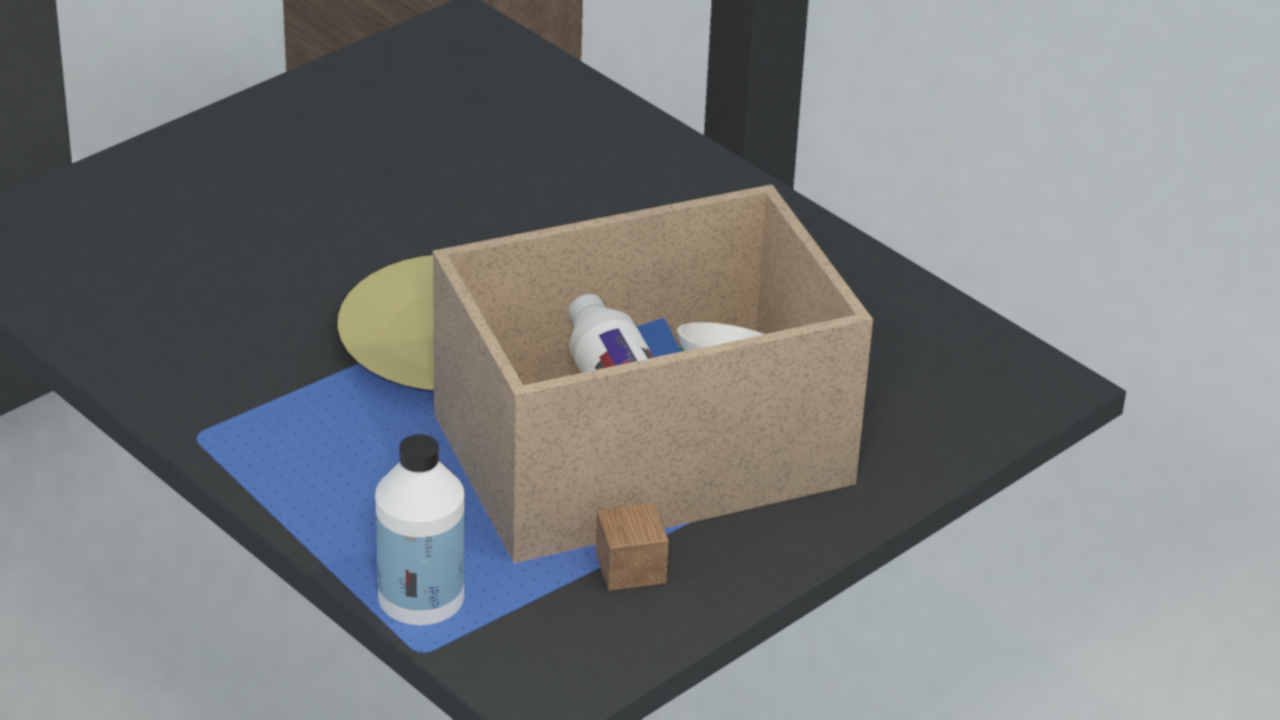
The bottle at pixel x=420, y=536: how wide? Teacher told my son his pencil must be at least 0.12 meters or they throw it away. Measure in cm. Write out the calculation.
Depth ≈ 225.0 cm
Opposite edges: (376, 529), (463, 529)
Size in the image = 463 − 376 = 87 px
Focal length ≈ 2960 px
Real size = depth × size in the image ÷ focal length = 225.0 × 87 ÷ 2960 = 6.6 cm
